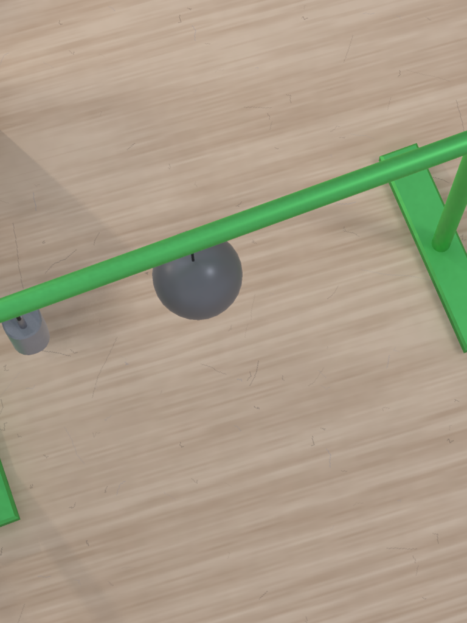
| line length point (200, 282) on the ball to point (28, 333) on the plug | 10.9cm |
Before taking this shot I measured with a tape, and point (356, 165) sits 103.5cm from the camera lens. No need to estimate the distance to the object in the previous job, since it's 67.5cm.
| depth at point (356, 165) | 103.5cm |
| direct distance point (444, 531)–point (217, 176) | 30.8cm |
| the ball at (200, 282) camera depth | 83.7cm |
